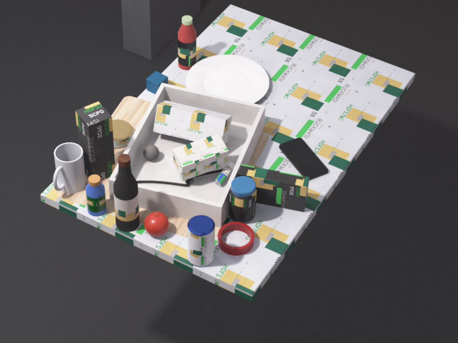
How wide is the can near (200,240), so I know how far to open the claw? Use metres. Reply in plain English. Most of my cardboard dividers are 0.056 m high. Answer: Maybe 0.06 m.
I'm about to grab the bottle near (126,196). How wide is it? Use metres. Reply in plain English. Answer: 0.06 m, roughly.
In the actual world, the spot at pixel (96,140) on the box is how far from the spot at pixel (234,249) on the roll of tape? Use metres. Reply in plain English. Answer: Around 0.45 m.
